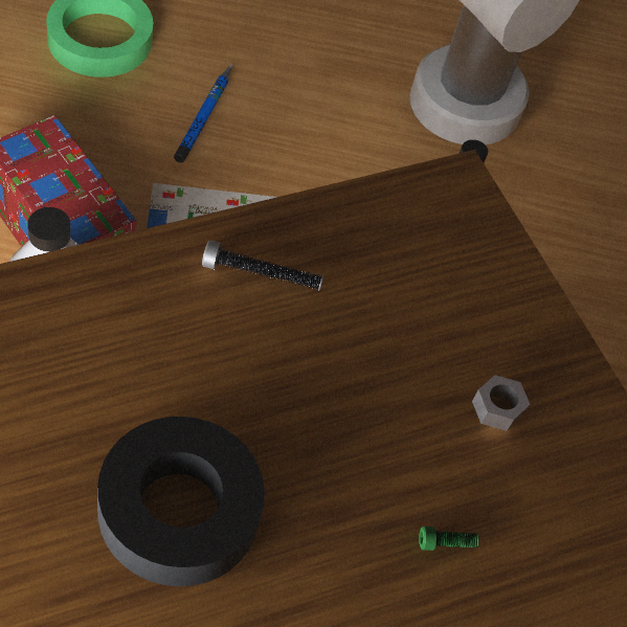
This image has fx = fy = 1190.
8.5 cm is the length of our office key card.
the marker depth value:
115.5 cm.
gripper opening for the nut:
2.4 cm.
